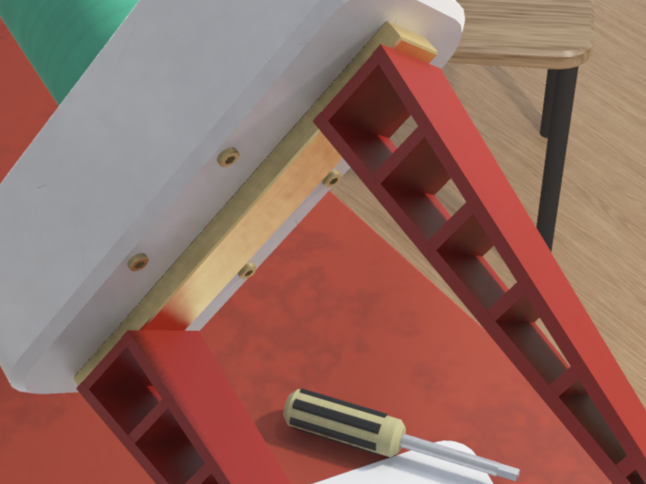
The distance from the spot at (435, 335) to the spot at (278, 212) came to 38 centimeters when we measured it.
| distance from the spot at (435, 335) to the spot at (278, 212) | 38 centimeters. |
